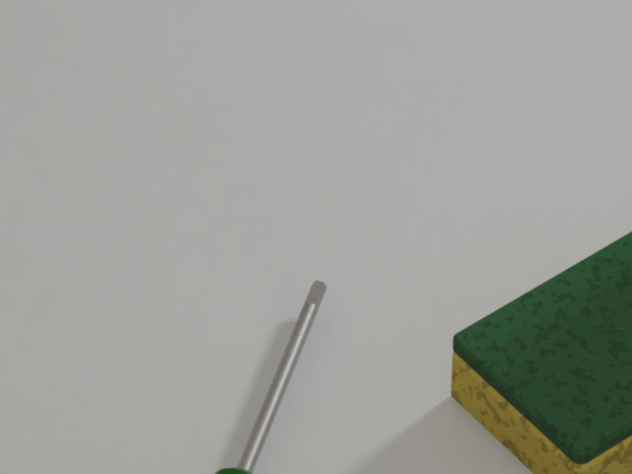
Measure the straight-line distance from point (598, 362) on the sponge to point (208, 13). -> about 21.9 cm
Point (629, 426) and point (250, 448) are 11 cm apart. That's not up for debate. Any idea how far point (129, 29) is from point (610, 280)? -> about 21.4 cm
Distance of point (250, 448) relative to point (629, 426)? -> 11 cm
